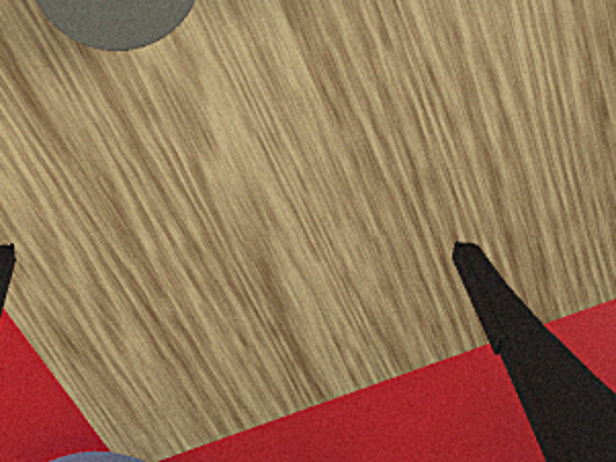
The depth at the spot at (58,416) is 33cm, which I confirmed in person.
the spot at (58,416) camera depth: 33cm.
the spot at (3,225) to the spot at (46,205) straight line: 2cm.
